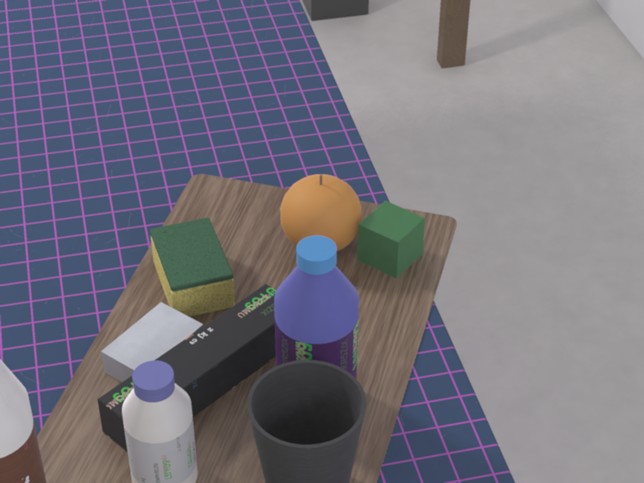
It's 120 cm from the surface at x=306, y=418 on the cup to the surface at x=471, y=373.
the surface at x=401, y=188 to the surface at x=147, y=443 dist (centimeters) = 160.9
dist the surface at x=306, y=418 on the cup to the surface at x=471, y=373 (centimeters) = 120
